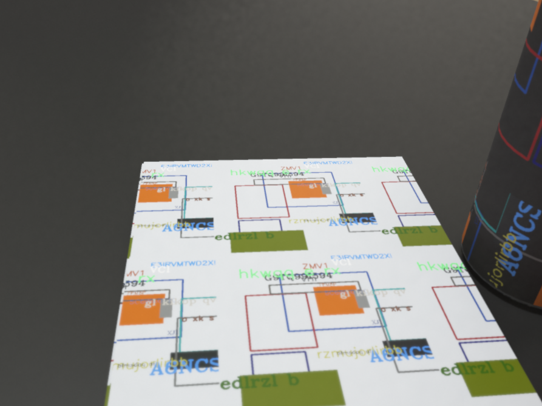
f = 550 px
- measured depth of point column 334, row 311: 199 mm
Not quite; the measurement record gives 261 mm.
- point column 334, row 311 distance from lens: 261 mm
